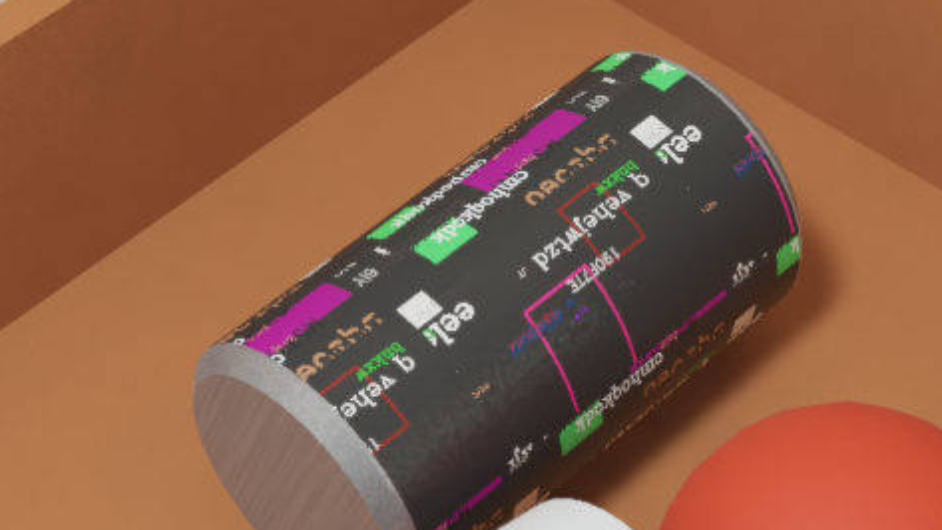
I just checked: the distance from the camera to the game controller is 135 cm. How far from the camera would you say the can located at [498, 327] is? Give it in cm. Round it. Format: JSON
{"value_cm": 51}
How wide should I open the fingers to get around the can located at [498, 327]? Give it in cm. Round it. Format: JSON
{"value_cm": 6}
